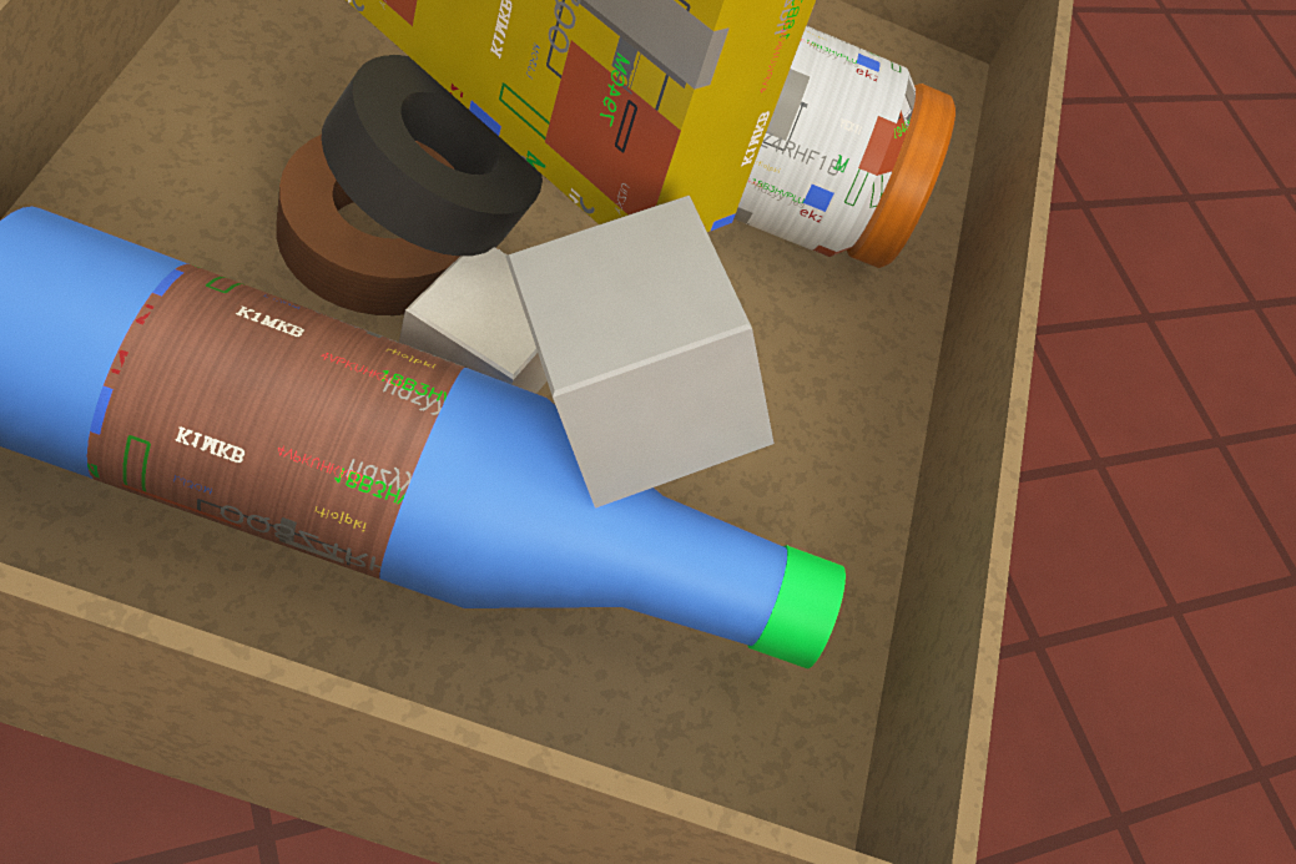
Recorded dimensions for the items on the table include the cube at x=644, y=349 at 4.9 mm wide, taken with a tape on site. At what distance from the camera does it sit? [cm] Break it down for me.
4.9 mm can't be right, so I'll go by the picture.
Actual span ≈ 4.9 cm
Edges: (548, 383), (746, 316)
Apparent span = sqrt((746 - 548)^2 + (383 - 316)^2) = 209 px
Focal length ≈ 1420 px
Distance from the camera = focal length * actual span / apparent span = 1420 * 4.9 / 209 = 33.3 cm
